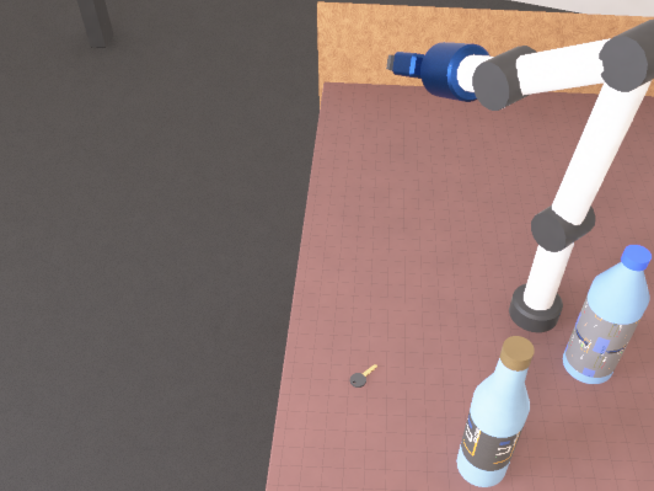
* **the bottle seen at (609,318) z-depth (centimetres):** 78
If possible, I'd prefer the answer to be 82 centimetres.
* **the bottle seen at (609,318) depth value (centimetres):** 78
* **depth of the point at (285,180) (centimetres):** 218.3
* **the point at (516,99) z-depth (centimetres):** 73
